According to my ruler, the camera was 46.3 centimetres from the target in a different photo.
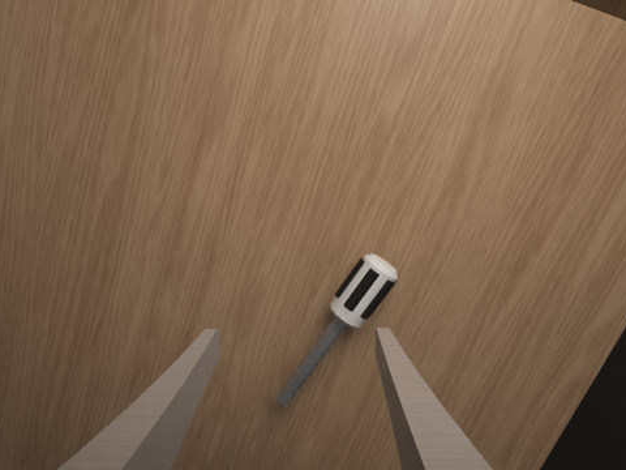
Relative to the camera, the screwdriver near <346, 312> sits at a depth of 20.6 centimetres.
